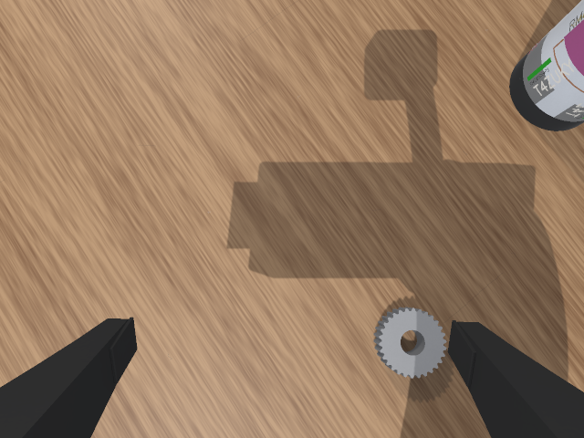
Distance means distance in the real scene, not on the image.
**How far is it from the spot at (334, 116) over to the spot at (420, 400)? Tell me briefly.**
16.6 cm

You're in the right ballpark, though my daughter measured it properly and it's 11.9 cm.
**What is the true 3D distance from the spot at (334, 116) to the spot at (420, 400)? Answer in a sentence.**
I get 11.9 cm.

